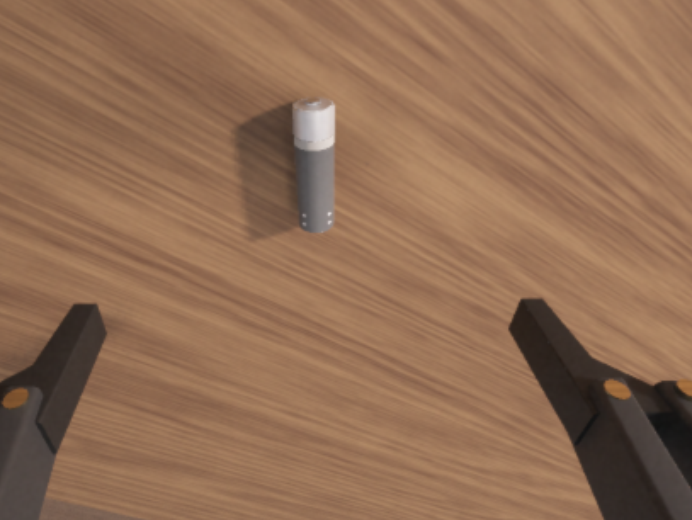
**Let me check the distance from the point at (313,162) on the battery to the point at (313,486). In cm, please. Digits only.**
27.8

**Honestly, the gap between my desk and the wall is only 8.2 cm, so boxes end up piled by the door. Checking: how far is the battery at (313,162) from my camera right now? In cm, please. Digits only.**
15.7

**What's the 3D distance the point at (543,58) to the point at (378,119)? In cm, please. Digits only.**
5.8

